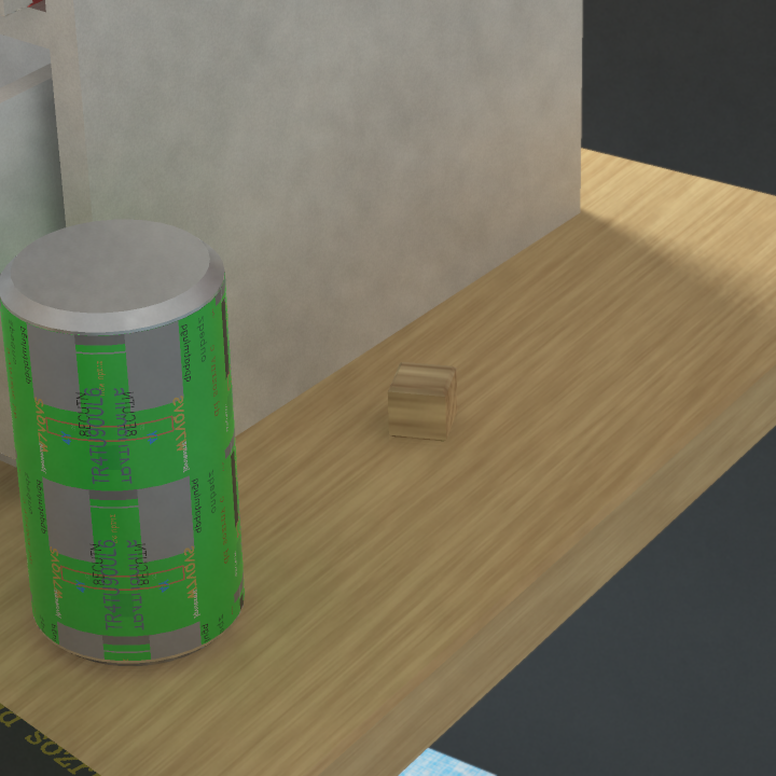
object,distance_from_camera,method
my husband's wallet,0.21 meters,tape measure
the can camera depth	0.801 meters
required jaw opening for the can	0.064 meters
